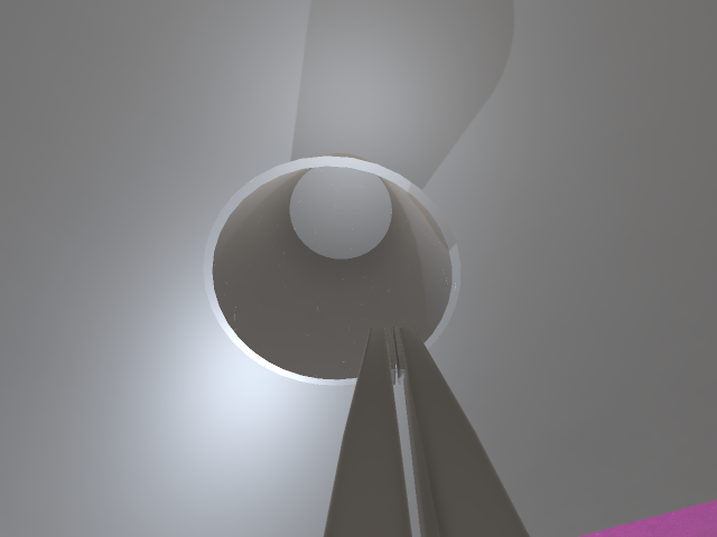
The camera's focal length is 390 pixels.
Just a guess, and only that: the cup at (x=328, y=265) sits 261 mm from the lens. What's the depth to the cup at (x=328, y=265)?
218 mm.
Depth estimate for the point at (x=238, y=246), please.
150 mm.
